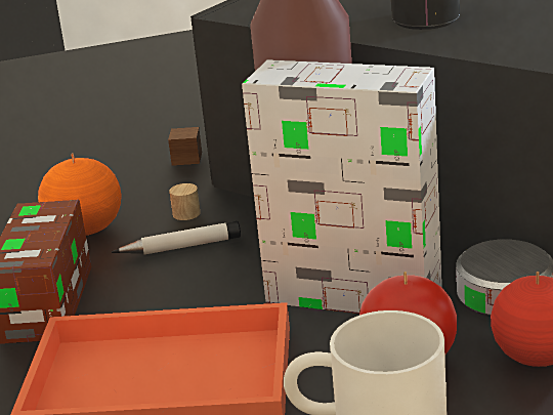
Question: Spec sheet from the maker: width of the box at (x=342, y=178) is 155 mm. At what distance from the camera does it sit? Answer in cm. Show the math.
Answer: Real span ≈ 15.5 cm (as stated)
Opposite edges: (253, 189), (438, 182)
Span in pixels = √((438 - 253)² + (189 - 182)²) = 185 px
Focal length ≈ 1170 px
Distance from the camera = focal length × real span / span in pixels = 1170 × 15.5 / 185 = 98.0 cm
